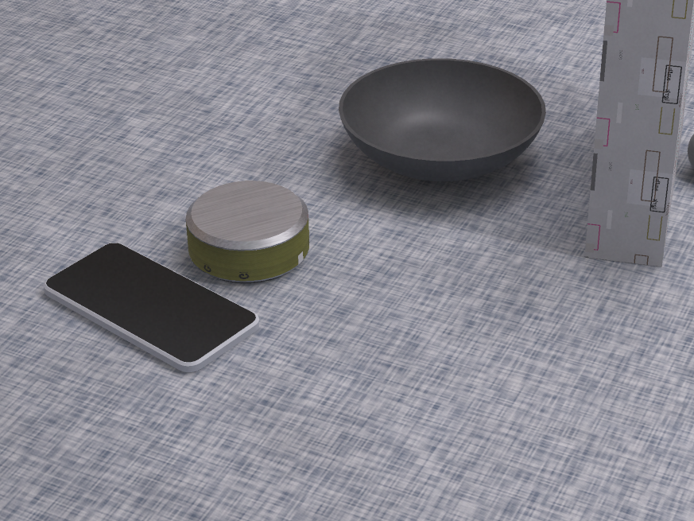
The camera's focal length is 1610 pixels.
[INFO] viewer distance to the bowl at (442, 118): 1.281 m
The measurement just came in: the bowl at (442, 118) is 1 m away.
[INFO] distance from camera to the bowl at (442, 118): 1 m
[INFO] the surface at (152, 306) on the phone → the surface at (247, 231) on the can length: 0.065 m
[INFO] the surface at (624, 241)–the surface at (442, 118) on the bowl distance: 0.177 m
